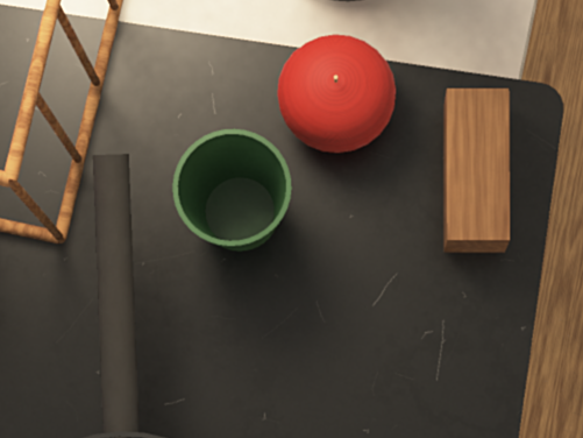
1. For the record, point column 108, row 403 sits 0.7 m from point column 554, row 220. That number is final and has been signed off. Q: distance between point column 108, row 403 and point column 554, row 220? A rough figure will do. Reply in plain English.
It comes to 0.7 m.
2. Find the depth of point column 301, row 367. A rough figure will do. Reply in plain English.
The depth is 1.1 m.
